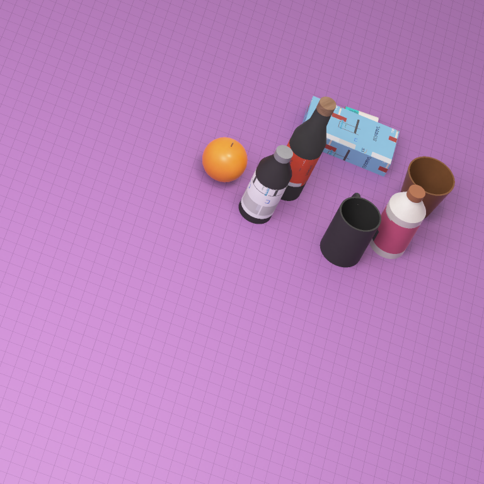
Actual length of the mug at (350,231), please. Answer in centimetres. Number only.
13
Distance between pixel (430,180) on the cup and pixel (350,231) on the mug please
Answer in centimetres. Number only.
27
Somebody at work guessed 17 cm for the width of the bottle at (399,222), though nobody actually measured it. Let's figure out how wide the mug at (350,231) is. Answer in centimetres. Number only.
7
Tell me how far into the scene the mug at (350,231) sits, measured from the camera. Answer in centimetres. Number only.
395
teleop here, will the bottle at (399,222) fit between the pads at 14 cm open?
Yes.
